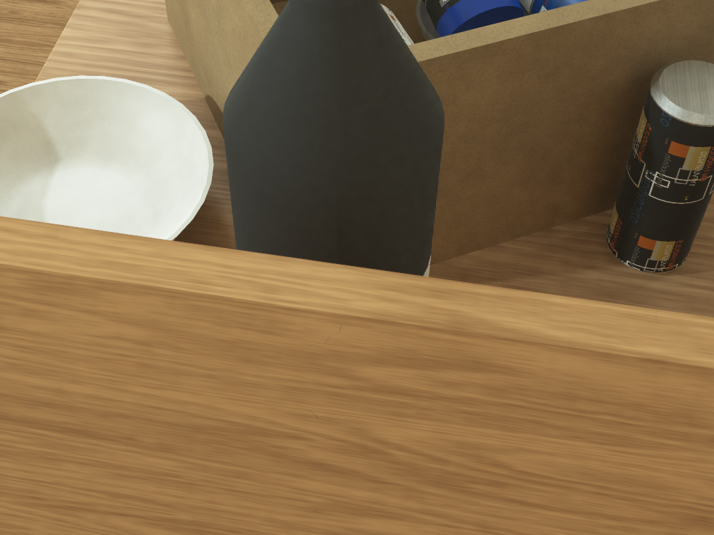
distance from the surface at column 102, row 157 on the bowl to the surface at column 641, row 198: 0.36 m
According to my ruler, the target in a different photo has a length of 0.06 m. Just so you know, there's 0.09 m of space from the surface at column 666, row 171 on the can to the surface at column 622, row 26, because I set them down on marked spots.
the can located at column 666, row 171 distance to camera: 0.63 m
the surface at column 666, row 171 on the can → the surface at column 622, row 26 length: 0.09 m
